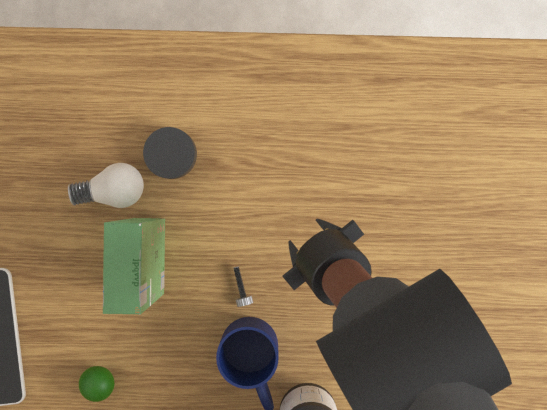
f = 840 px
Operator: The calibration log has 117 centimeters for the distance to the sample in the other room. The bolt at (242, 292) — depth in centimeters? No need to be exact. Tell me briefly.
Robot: Close to 95 centimeters.
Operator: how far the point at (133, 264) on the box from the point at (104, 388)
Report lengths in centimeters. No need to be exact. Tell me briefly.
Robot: roughly 21 centimeters
